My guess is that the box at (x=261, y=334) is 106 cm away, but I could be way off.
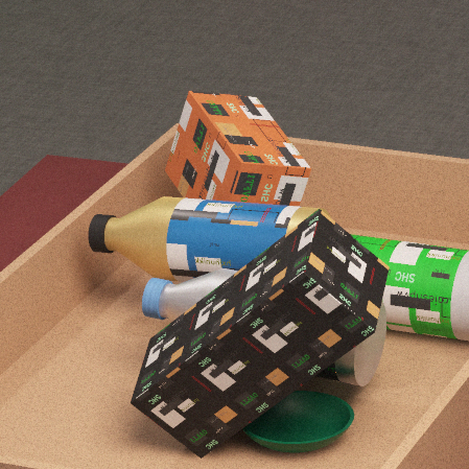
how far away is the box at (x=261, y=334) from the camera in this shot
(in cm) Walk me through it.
Actual size ≈ 20.0 cm
Edge pixels: (152, 420), (370, 252)
Apparent size = sqrt((370 - 152)^2 + (420 - 252)^2) = 275 px
Focal length ≈ 2960 px
Distance = focal length * actual size / apparent size = 2960 * 20.0 / 275 = 215.3 cm
